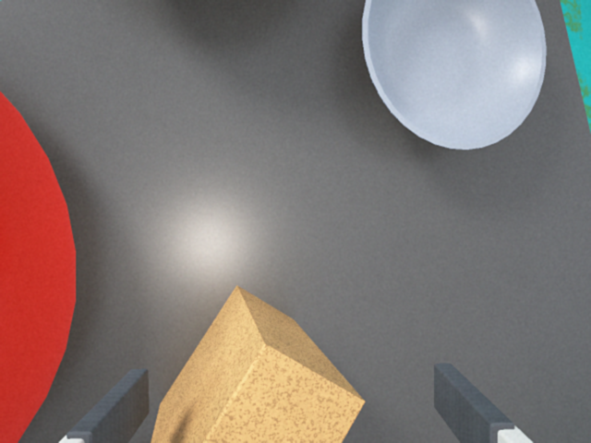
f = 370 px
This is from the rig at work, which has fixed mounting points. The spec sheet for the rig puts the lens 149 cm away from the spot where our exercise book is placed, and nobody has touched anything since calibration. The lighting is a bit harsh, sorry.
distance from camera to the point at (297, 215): 21 cm.
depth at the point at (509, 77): 22 cm.
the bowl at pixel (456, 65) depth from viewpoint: 23 cm.
